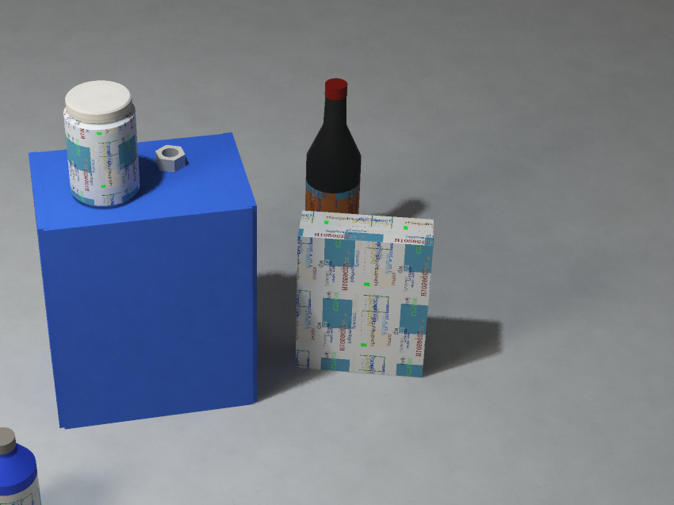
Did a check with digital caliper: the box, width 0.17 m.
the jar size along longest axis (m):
0.15
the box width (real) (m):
0.17
